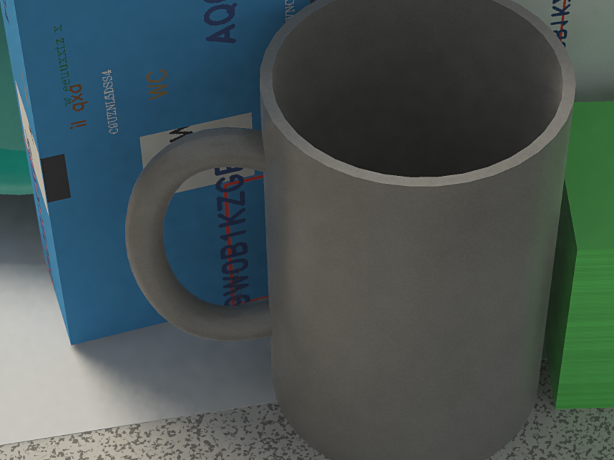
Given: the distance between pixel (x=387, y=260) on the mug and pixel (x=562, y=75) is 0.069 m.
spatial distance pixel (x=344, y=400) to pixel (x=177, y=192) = 0.083 m.
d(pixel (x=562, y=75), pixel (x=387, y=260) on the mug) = 0.069 m.
